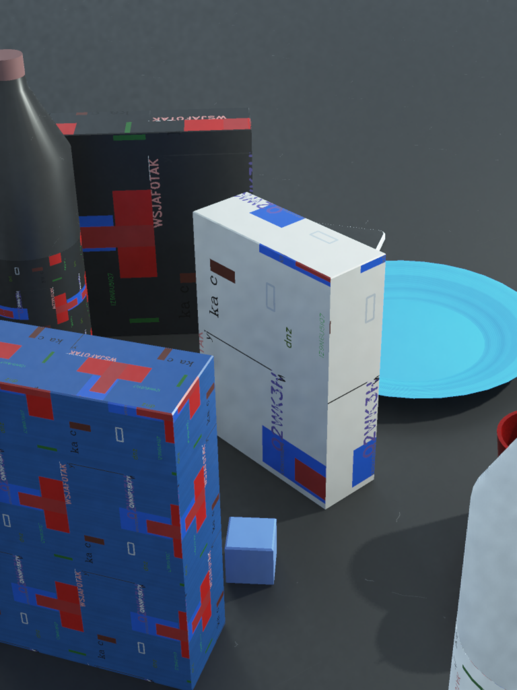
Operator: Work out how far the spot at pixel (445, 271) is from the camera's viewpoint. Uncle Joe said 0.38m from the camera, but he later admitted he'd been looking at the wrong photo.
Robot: approximately 1.133m
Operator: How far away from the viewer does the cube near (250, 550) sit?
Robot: approximately 0.752m
